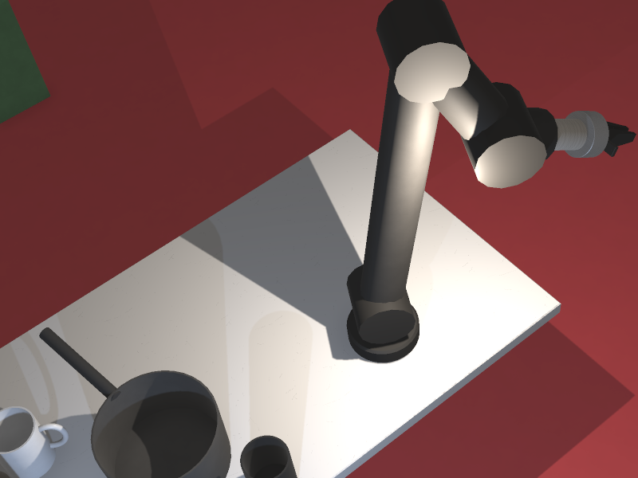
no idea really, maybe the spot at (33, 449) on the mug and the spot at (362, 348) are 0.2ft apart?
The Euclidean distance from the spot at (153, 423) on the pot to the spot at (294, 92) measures 5.9ft.
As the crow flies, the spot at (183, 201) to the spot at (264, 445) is 5.1ft.
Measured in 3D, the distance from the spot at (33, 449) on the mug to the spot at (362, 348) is 1.8ft.
